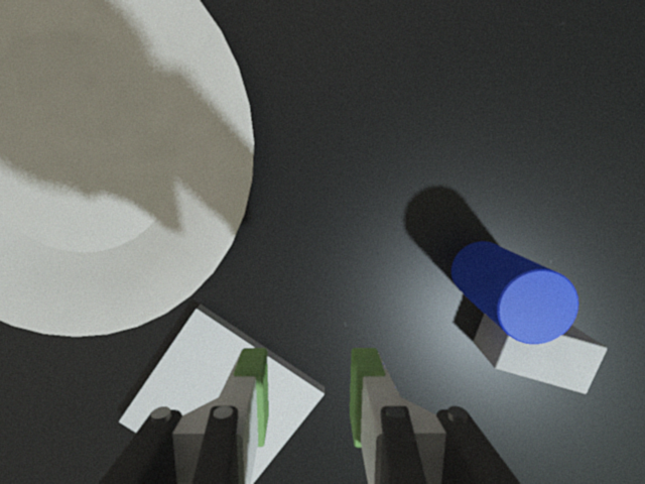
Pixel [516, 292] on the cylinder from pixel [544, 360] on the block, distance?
Around 0.07 m
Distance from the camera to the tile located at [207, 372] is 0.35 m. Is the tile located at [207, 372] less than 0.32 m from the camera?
No
